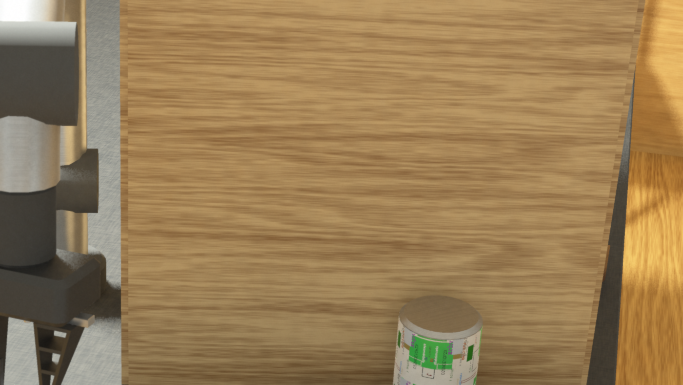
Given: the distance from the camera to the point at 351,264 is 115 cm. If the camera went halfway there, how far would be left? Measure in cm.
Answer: 57.5 cm
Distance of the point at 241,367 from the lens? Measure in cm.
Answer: 118.4 cm
